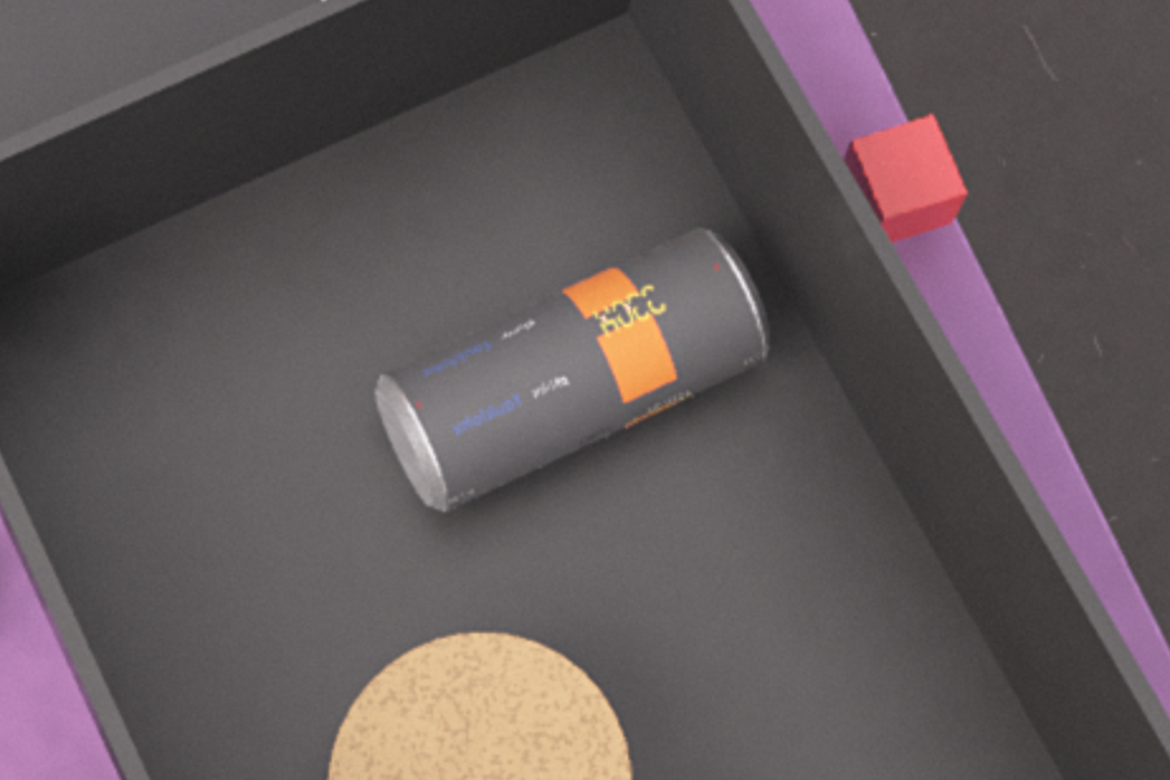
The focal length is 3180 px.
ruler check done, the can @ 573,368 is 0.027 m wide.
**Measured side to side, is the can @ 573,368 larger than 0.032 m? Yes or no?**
no

